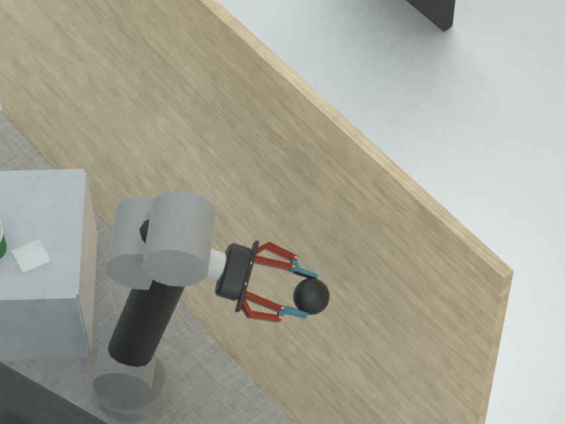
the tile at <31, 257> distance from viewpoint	266 cm
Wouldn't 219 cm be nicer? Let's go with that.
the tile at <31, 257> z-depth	266 cm
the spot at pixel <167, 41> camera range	277 cm
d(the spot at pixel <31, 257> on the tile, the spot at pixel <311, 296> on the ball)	52 cm
